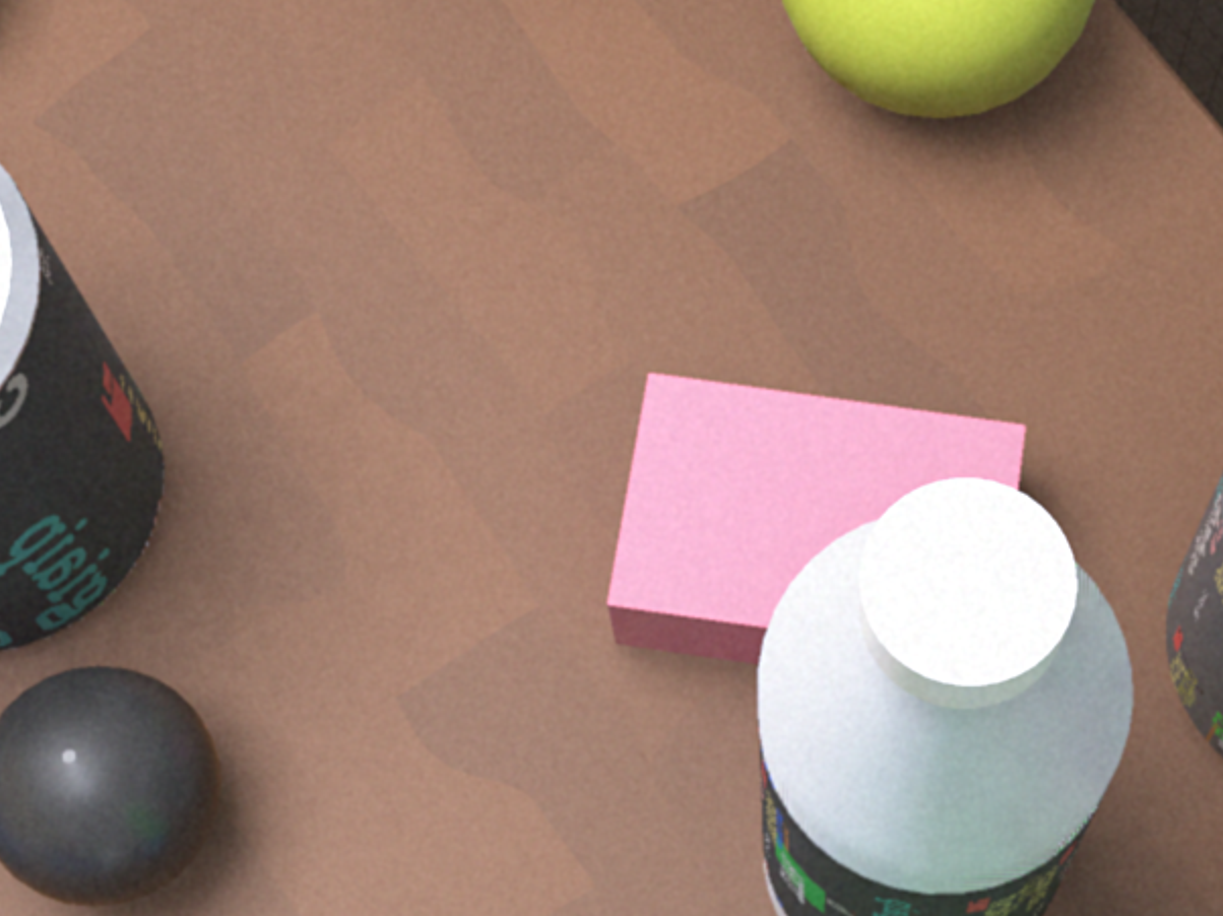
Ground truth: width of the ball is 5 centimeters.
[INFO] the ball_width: 5 centimeters
